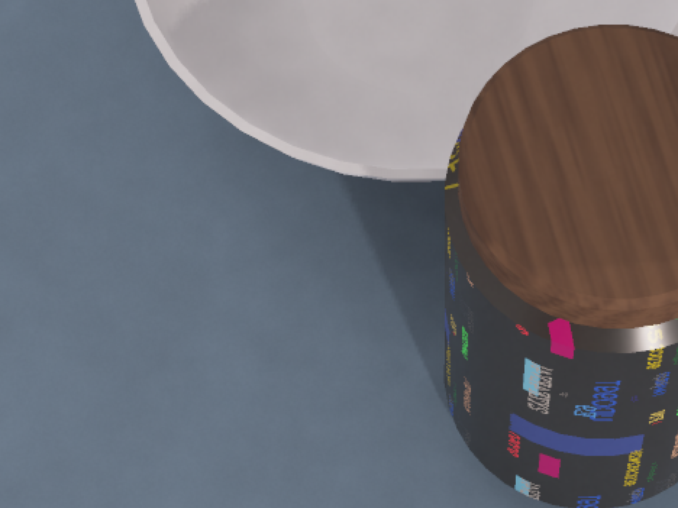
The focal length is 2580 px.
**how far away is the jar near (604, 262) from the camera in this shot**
587mm

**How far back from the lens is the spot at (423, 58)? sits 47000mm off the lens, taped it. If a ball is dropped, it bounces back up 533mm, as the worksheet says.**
That 47000mm doesn't fit this picture. I'd estimate 766mm.

